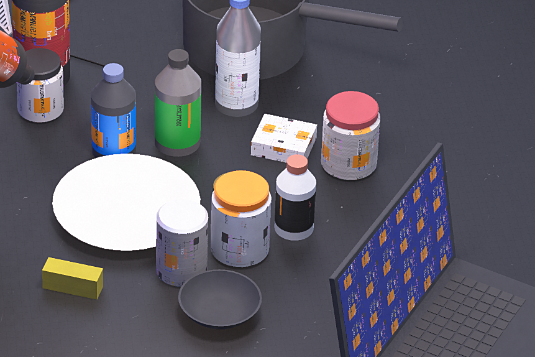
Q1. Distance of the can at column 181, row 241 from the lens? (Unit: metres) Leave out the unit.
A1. 3.95

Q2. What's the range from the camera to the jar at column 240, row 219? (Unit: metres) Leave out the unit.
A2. 3.97

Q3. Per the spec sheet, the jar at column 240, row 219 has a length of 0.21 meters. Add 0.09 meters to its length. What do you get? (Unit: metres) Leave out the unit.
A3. 0.3

